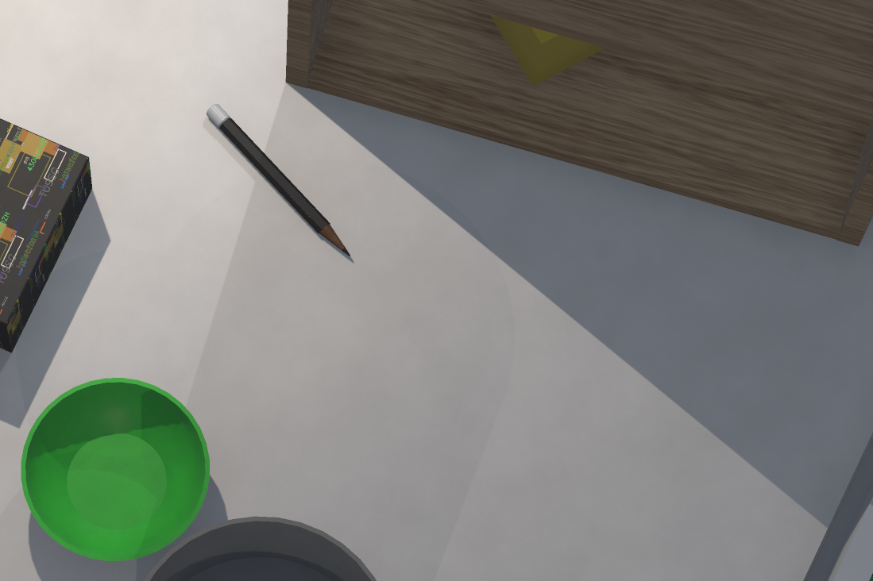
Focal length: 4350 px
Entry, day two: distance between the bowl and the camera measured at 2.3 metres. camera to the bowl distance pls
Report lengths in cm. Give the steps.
Depth ~ 230.0 cm (given)
So the depth is 230.0 cm.
